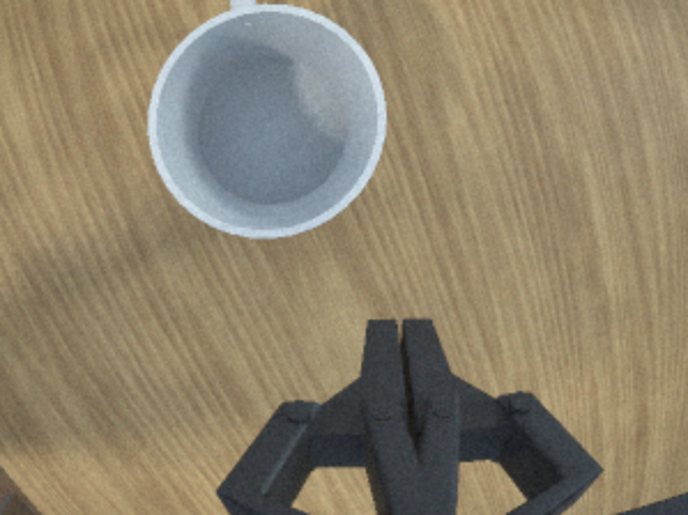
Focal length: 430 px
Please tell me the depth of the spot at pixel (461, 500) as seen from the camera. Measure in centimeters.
30.8 cm
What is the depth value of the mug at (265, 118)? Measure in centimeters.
21.7 cm
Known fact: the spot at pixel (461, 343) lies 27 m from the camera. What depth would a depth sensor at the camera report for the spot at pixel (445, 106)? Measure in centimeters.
23.3 cm
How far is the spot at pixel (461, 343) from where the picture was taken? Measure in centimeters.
It looks closer to 27 cm, so I'd double-check that 27 m.
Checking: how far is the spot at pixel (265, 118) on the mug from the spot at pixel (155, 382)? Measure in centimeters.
17.2 cm
